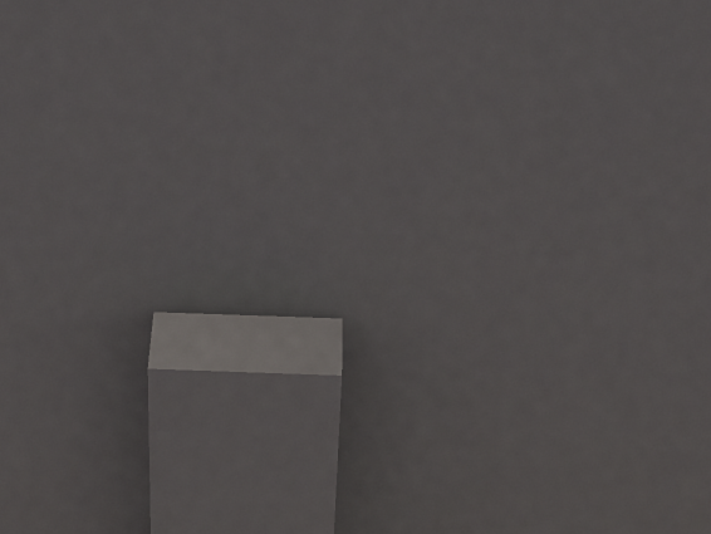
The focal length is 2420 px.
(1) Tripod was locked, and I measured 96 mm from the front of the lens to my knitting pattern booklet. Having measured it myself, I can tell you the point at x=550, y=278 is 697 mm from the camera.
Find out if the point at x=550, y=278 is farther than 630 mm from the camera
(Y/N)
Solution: Y
